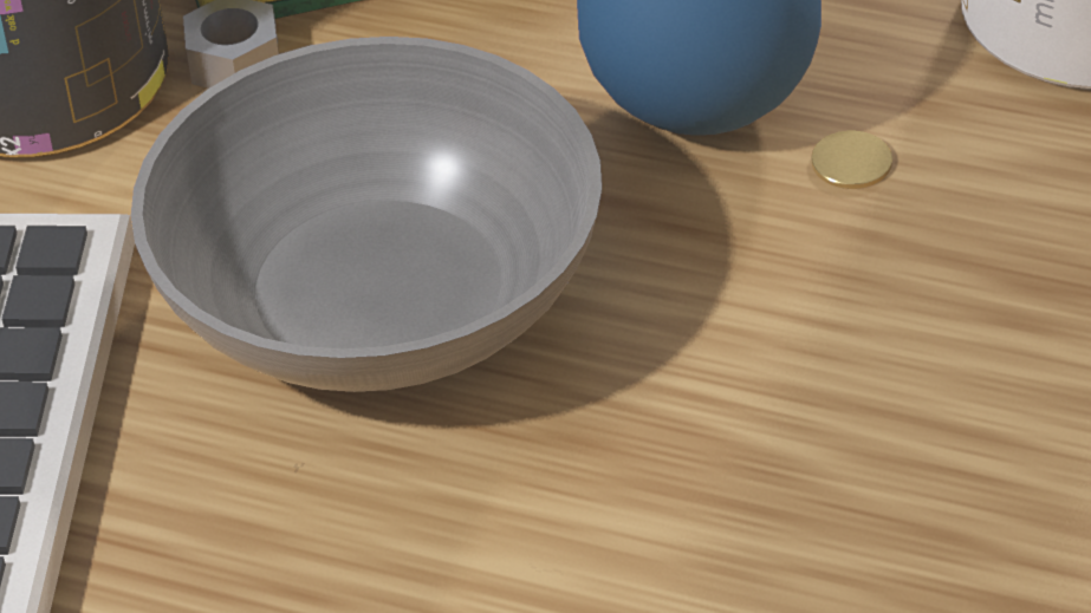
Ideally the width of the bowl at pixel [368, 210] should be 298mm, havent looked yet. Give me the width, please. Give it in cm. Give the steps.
Distance ≈ 77.5 cm
Opposite edges: (133, 228), (598, 200)
Size in the image = √((598 − 133)² + (228 − 200)²) = 466 px
Focal length ≈ 3070 px
Real size = distance × size in the image ÷ focal length = 77.5 × 466 ÷ 3070 = 11.8 cm
